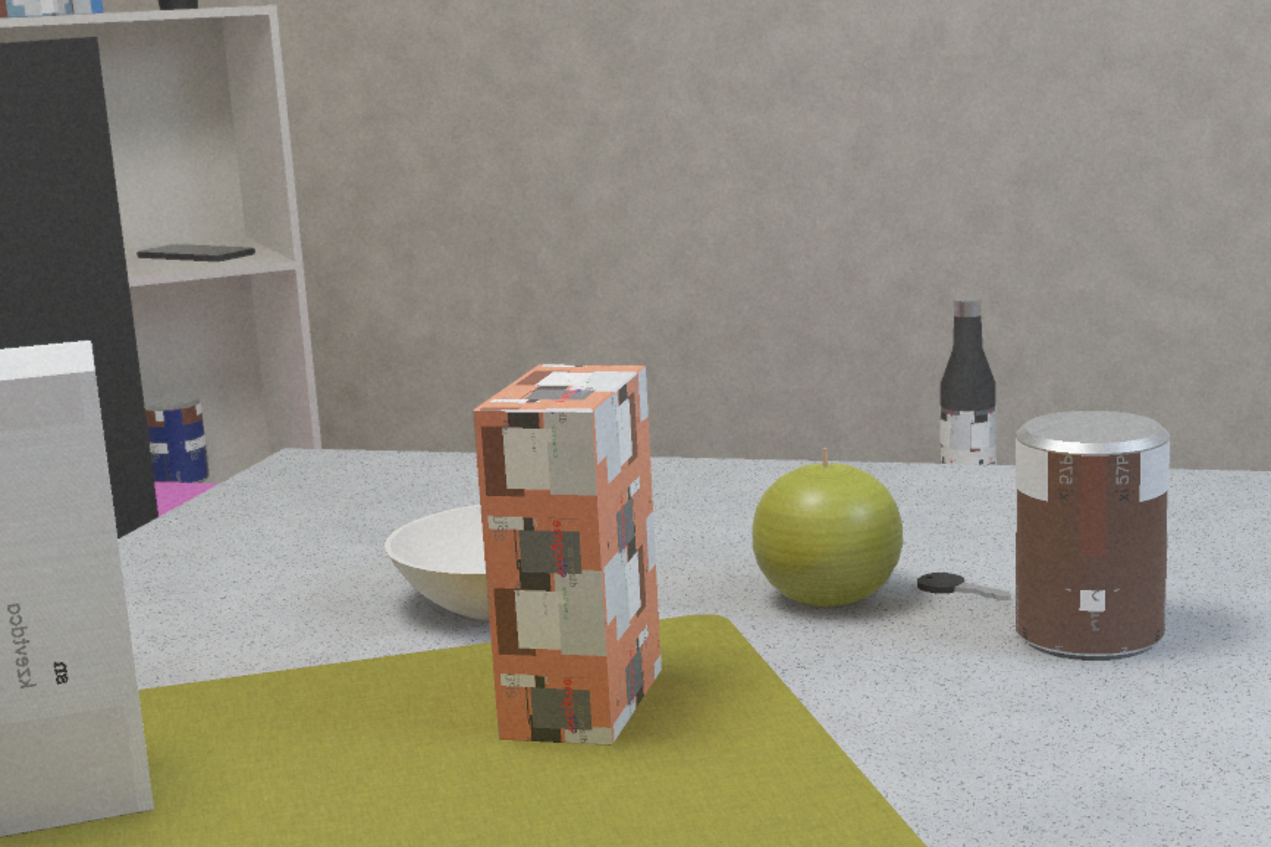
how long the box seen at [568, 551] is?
17.4 cm.
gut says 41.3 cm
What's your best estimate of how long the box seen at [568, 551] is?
17.4 cm or so.
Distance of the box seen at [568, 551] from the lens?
It's about 78.6 cm away.
